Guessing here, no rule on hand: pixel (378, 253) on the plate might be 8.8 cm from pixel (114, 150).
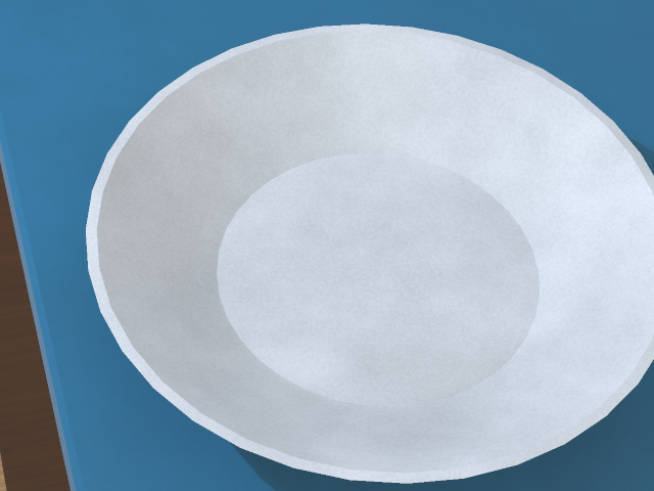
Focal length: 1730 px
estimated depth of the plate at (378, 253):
49.4 cm
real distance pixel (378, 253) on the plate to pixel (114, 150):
8 cm
